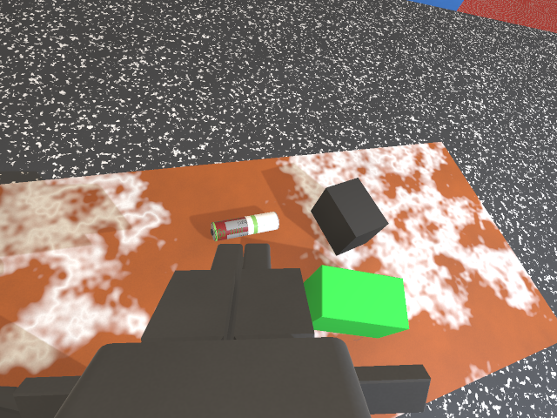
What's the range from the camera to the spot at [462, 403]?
Estimated at 223 mm.

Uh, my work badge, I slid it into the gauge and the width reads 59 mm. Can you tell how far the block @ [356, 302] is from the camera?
I'd say 198 mm.

